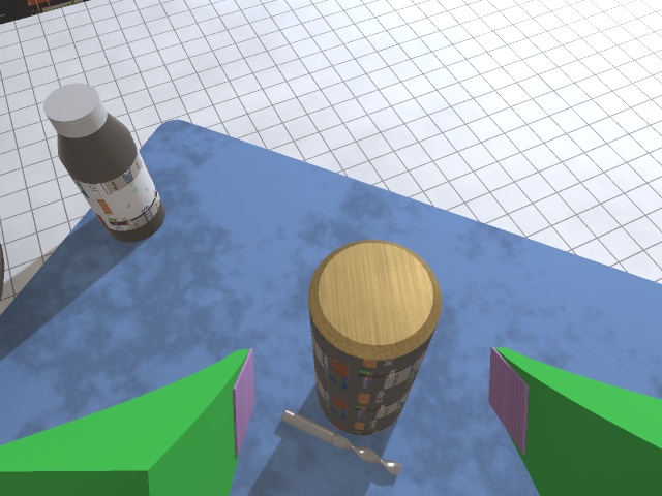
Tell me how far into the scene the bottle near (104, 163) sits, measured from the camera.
314 millimeters
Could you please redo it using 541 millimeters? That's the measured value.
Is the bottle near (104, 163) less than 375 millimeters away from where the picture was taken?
No
